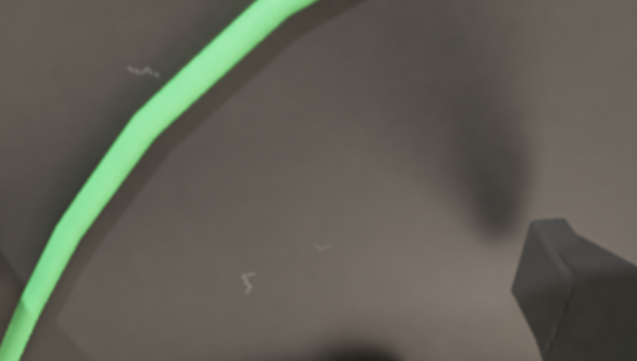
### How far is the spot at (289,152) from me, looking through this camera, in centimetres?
10.1

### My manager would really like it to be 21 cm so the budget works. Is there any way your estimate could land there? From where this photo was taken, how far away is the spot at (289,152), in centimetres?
10.1

